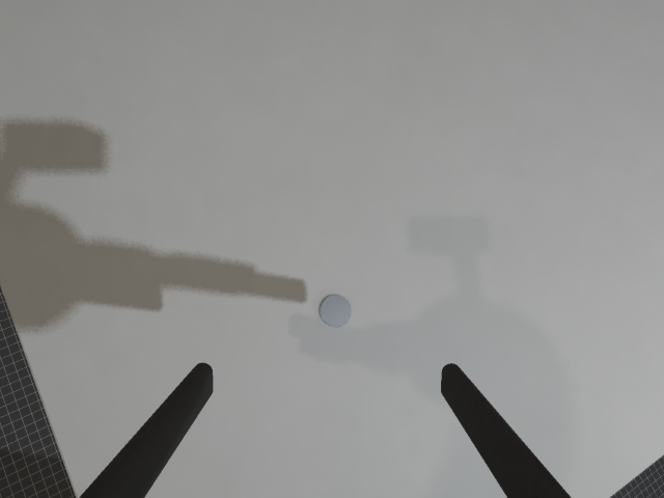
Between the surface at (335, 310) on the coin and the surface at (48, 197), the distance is 20cm.
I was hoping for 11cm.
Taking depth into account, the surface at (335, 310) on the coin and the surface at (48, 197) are 20cm apart.
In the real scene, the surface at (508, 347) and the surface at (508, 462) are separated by 19cm, point to point.
